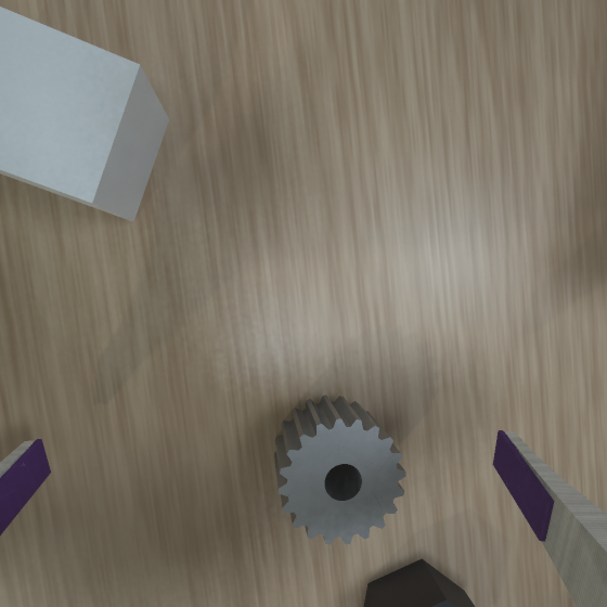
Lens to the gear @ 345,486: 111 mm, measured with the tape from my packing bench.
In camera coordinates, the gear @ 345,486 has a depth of 111 mm.
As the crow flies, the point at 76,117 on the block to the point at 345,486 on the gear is 106 mm.
